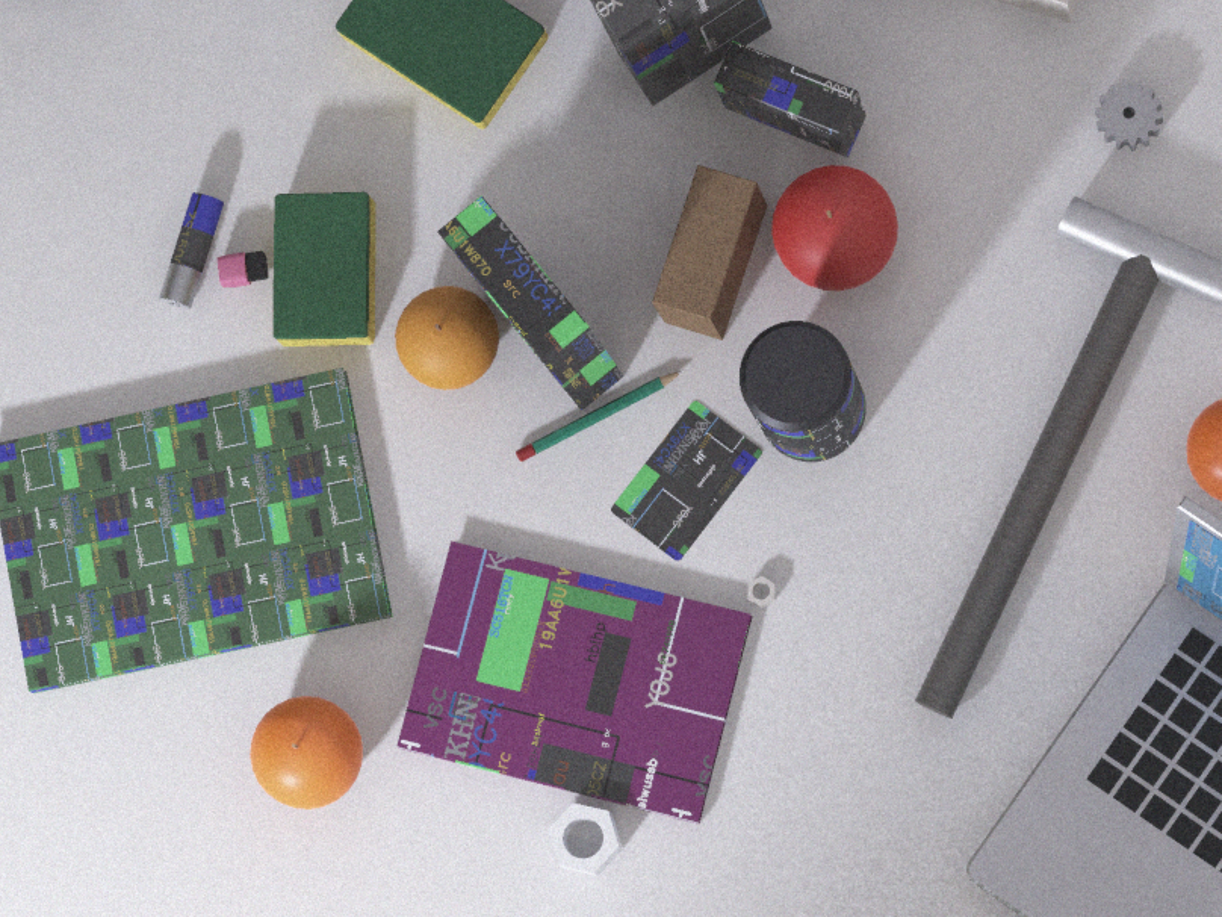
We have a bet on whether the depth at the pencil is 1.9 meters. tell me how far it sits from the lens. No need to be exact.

3.1 meters from the camera.

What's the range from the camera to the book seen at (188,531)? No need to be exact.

Maybe 3.1 meters.

